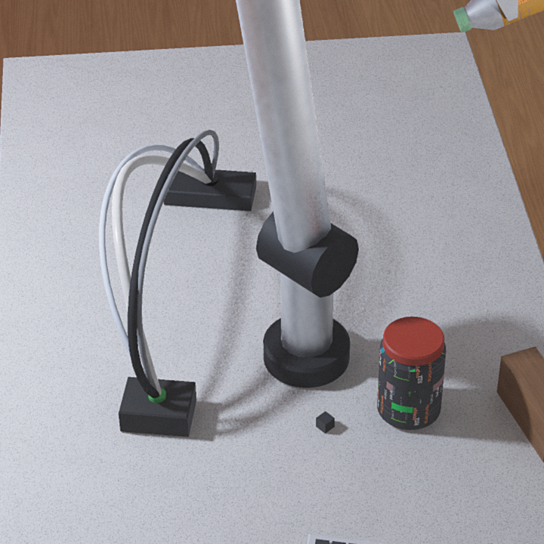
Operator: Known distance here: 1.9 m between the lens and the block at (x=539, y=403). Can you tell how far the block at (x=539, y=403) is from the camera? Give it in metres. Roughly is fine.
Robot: 1.9 m
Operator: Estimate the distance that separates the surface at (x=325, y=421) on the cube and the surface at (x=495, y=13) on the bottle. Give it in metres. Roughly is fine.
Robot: About 0.5 m
